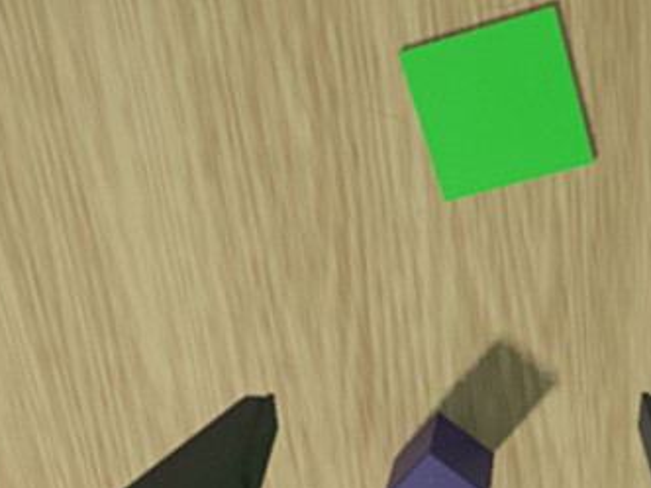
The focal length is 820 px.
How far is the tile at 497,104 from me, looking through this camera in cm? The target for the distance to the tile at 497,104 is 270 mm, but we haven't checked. 30 cm
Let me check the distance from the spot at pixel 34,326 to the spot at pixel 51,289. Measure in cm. 2.1 cm
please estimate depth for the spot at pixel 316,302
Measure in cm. 34.8 cm
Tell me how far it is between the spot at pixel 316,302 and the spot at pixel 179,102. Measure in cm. 9.6 cm
